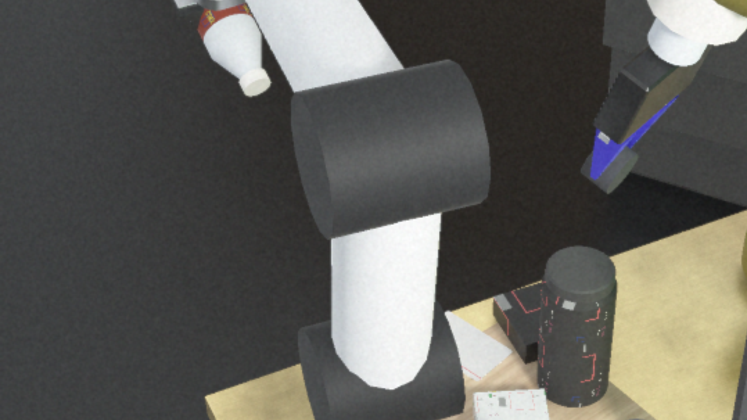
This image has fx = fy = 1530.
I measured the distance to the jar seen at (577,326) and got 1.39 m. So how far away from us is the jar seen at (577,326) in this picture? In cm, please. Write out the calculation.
Depth ≈ 139.0 cm (your figure)
So the depth is 139.0 cm.
